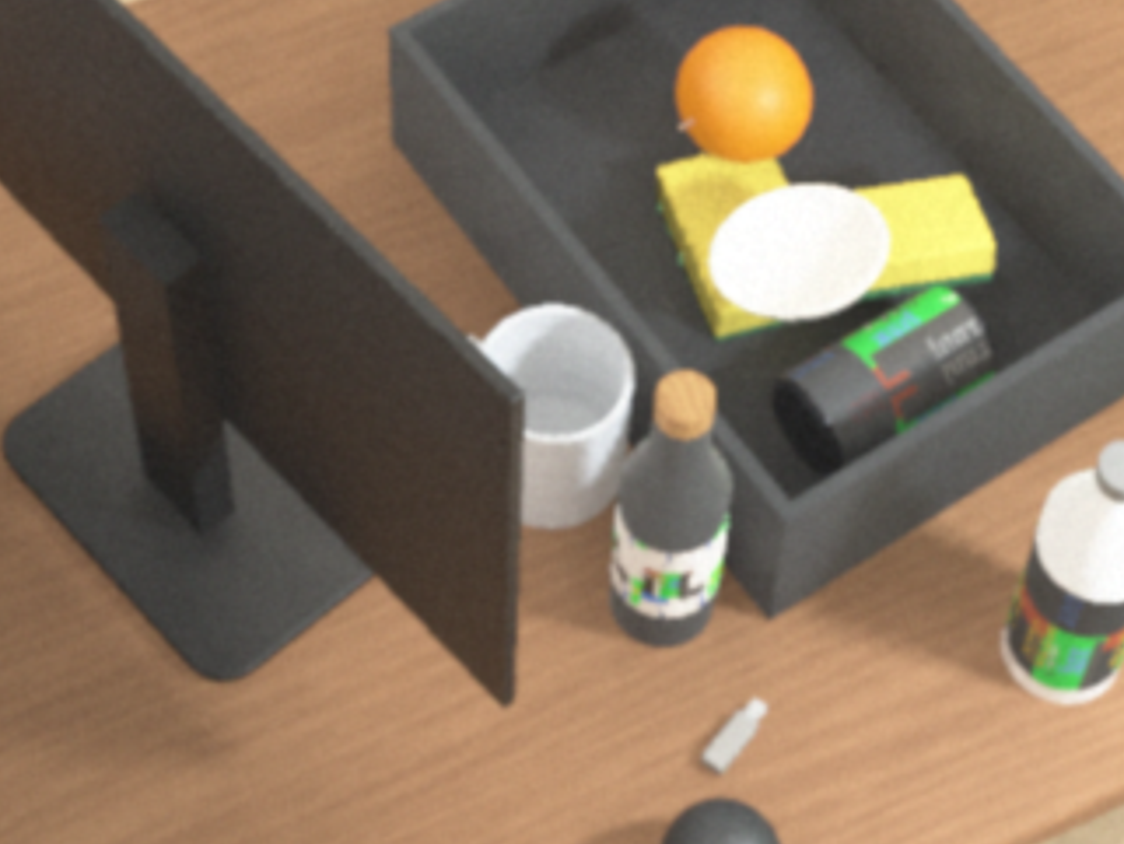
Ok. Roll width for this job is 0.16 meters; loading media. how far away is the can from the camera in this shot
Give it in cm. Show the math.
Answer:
True size ≈ 13.1 cm
Endpoints: (789, 437), (980, 319)
Apparent size = √((980 − 789)² + (437 − 319)²) = 225 px
Focal length ≈ 2980 px
Depth = focal length × true size ÷ apparent size = 2980 × 13.1 ÷ 225 = 173.5 cm
